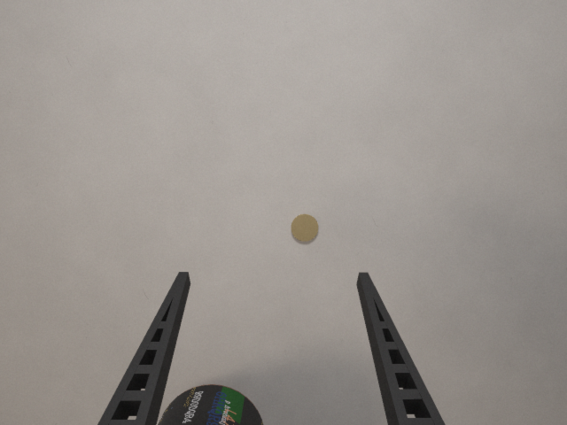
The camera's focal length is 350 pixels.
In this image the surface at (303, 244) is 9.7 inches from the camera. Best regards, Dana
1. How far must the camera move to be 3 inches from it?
6.7 inches
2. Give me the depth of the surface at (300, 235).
about 9.6 inches
